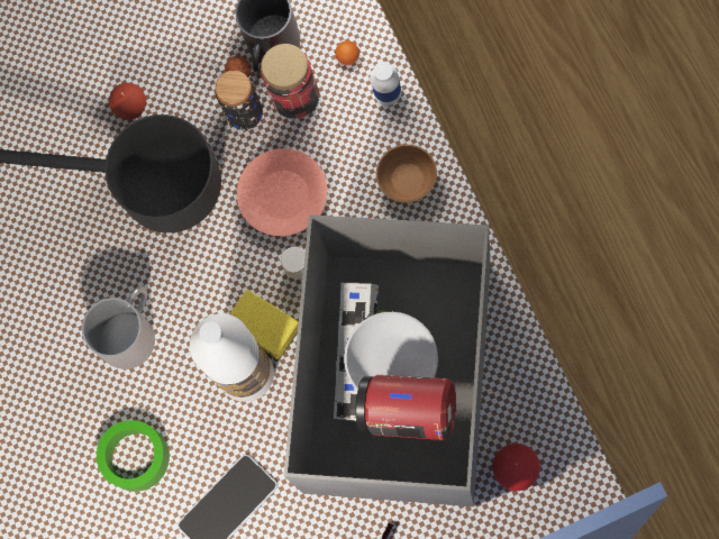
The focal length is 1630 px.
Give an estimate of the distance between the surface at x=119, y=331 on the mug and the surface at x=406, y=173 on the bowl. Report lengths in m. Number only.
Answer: 0.52
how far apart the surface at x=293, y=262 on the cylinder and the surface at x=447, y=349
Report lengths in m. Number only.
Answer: 0.27
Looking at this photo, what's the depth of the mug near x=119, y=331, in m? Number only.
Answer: 2.56
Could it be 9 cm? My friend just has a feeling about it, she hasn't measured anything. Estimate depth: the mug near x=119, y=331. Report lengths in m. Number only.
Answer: 2.56
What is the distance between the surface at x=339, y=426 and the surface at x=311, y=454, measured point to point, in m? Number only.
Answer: 0.06
